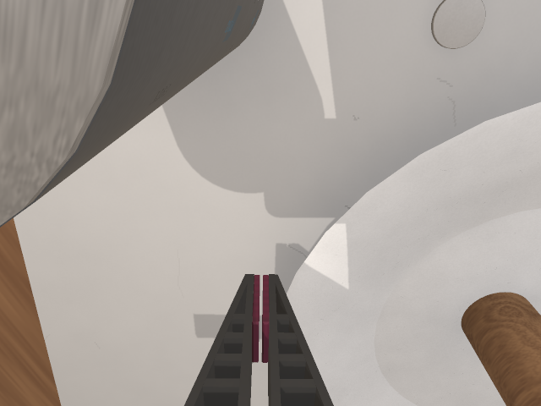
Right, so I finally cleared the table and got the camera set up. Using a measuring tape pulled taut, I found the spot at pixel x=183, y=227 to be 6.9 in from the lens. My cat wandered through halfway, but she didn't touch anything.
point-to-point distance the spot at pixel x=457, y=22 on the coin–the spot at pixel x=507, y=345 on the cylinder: 5.4 in
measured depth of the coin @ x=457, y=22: 5.1 in
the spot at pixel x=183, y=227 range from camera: 6.9 in
